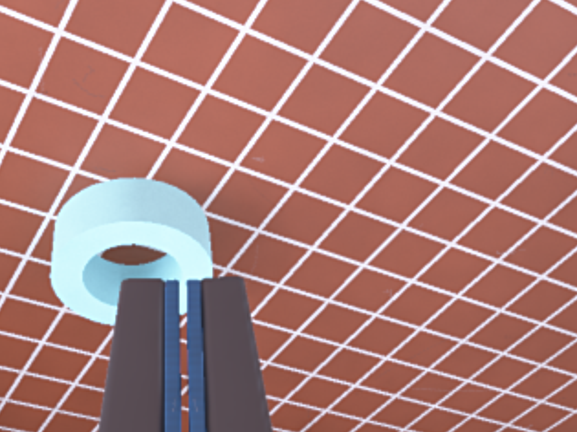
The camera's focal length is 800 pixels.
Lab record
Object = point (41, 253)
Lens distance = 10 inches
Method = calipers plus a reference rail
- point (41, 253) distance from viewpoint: 10 inches
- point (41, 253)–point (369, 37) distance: 4.9 inches
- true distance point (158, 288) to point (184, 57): 4.4 inches
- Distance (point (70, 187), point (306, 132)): 2.9 inches
